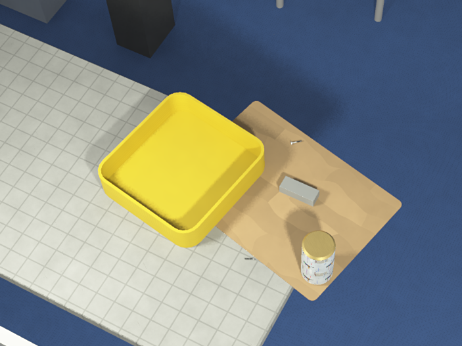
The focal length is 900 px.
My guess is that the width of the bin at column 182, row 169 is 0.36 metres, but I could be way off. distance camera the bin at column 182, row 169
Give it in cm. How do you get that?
True size ≈ 27.9 cm
Opposite edges: (137, 126), (229, 209)
Size in the image = √((229 - 137)² + (209 - 126)²) = 124 px
Depth = focal length · true size / size in the image = 900 · 27.9 / 124 = 202.5 cm
